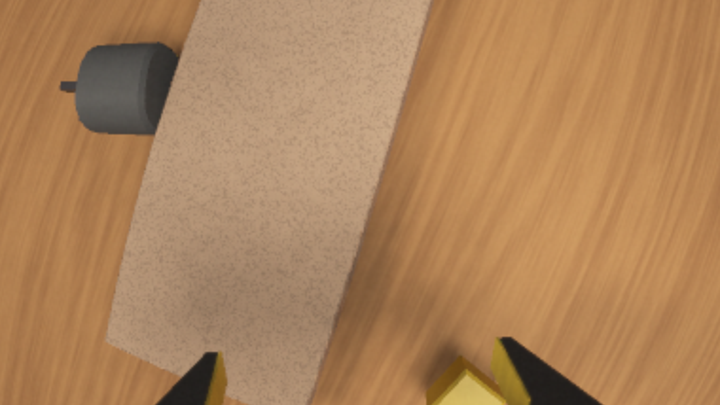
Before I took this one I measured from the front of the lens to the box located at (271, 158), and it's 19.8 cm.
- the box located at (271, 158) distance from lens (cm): 19.8
